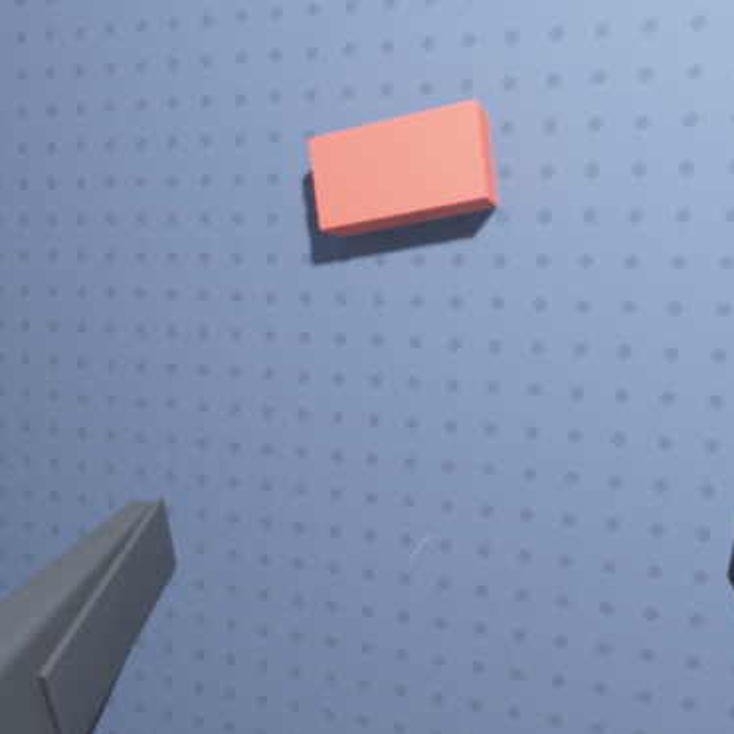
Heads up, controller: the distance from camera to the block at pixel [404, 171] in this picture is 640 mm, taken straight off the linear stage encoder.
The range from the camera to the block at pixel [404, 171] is 640 mm.
